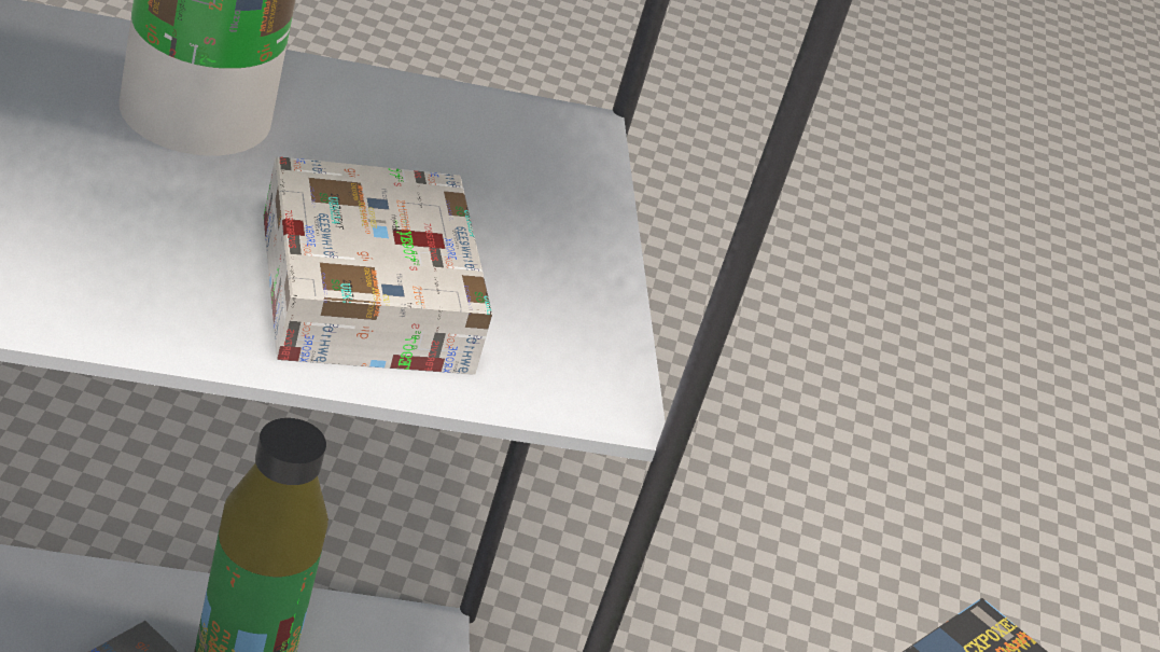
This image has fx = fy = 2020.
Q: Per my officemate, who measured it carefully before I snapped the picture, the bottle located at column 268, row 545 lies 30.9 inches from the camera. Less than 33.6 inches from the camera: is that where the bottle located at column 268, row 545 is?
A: Yep
